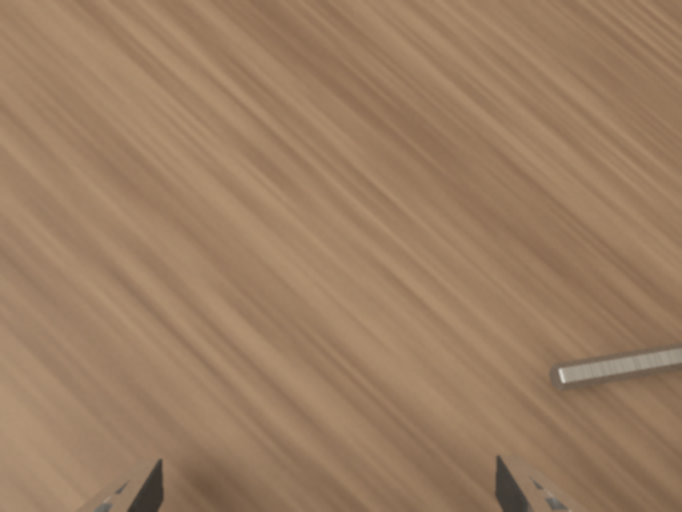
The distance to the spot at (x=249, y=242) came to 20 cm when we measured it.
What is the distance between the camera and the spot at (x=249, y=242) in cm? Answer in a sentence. The camera sees the spot at (x=249, y=242) at a depth of 20 cm.
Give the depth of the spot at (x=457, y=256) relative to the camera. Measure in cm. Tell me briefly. The spot at (x=457, y=256) is at a depth of 21.2 cm.
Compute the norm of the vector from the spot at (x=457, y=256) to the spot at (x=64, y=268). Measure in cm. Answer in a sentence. Taking depth into account, the spot at (x=457, y=256) and the spot at (x=64, y=268) are 12.4 cm apart.
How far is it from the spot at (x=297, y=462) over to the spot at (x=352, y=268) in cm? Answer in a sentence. The segment joining the spot at (x=297, y=462) and the spot at (x=352, y=268) has a length of 6.2 cm.
